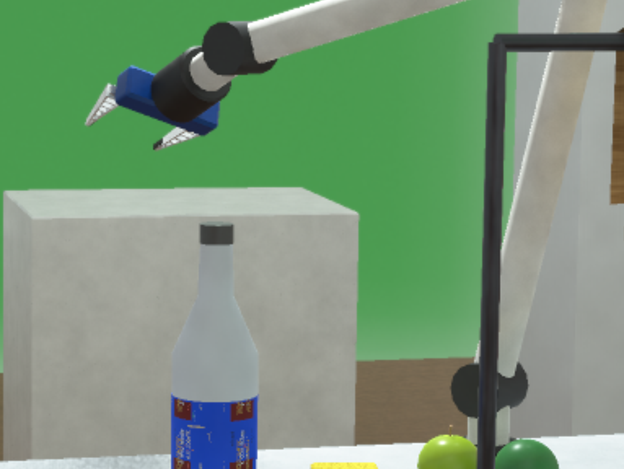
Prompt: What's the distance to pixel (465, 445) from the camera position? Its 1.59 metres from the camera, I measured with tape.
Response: 1.59 metres

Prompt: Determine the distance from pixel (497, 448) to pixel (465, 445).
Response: about 0.06 metres

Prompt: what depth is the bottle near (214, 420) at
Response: about 1.39 metres

